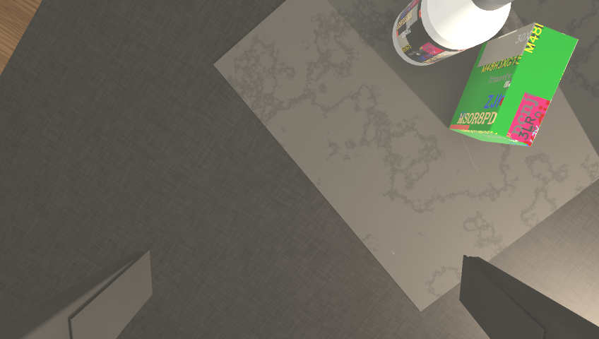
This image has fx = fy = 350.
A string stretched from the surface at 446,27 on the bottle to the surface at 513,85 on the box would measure 82 mm.
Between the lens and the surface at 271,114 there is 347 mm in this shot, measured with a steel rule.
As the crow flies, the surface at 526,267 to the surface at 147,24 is 455 mm.
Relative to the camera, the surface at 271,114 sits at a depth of 347 mm.
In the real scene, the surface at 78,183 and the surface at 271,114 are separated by 208 mm, point to point.
